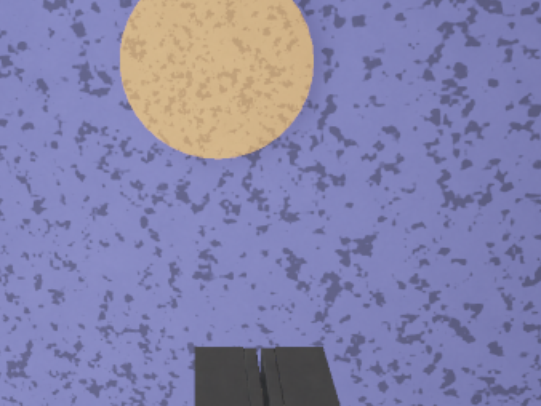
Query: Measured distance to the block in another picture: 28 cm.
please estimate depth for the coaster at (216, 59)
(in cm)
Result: 32.4 centimetres
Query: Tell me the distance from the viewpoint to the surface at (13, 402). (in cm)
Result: 40.8 centimetres
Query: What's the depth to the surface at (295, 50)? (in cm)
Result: 32.2 centimetres
